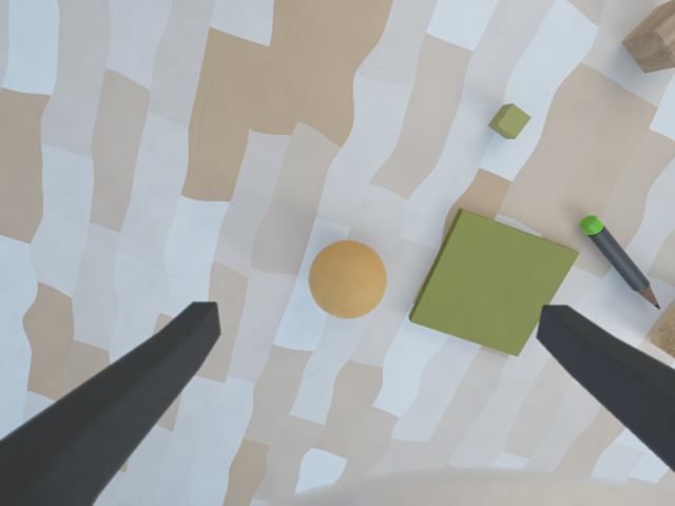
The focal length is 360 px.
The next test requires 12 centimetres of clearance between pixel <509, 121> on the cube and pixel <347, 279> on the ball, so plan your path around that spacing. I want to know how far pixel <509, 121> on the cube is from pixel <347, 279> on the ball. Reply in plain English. About 15 centimetres.
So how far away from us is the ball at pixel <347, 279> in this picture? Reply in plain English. Its depth is about 23.6 centimetres.
